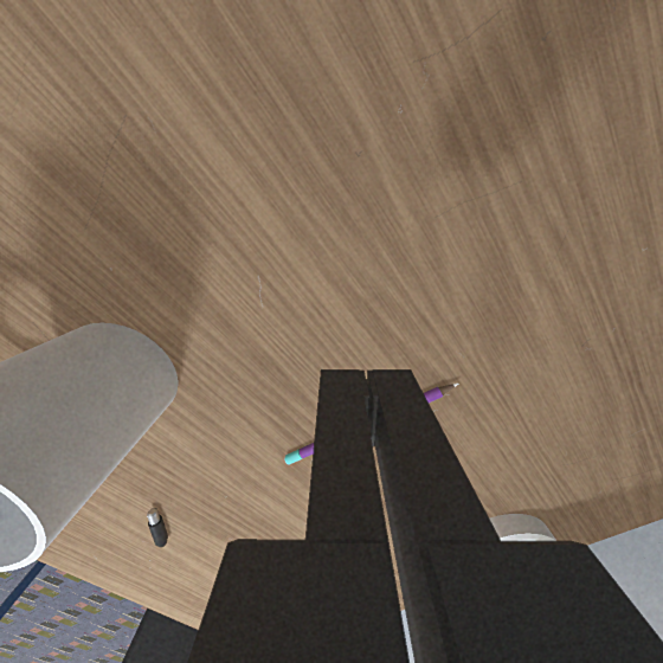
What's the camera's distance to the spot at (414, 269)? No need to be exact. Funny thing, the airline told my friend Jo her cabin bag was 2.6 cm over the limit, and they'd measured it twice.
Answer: 15 cm
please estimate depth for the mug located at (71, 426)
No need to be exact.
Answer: 11 cm
